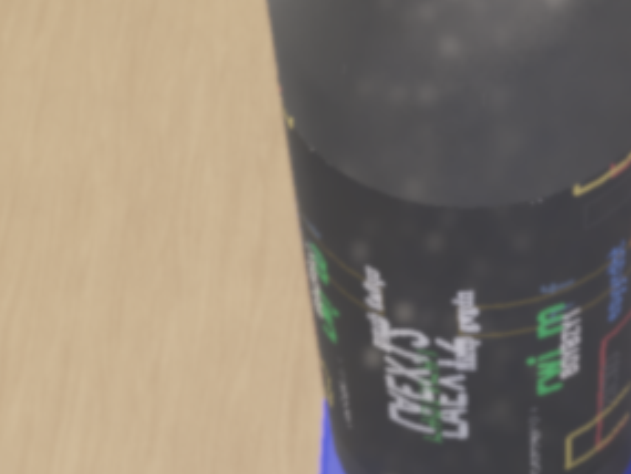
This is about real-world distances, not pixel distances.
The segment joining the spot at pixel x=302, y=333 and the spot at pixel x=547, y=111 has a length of 102.7 centimeters.
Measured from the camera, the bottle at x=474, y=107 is 29.1 centimeters away.
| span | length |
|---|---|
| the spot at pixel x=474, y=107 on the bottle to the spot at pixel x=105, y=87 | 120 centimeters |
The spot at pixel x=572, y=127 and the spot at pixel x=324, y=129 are 4.1 centimeters apart.
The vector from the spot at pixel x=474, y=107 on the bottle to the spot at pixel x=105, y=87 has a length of 120 centimeters.
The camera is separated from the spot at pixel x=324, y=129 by 30.9 centimeters.
